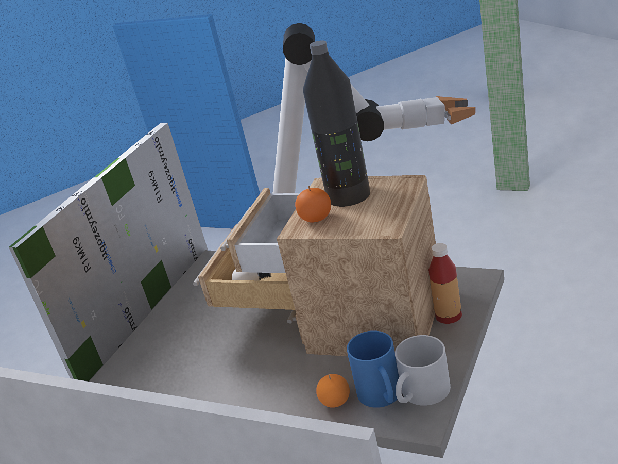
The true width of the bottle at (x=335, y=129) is 9 cm.
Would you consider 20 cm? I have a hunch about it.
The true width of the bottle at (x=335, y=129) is 9 cm.
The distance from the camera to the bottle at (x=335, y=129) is 143 cm.
